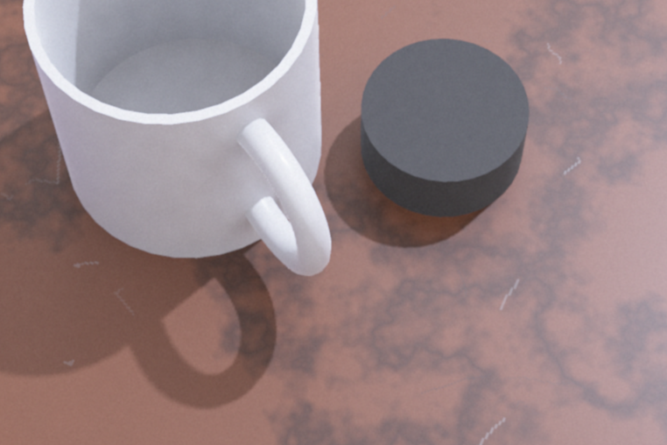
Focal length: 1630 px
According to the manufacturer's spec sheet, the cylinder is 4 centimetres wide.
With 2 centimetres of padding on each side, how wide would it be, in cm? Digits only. 8
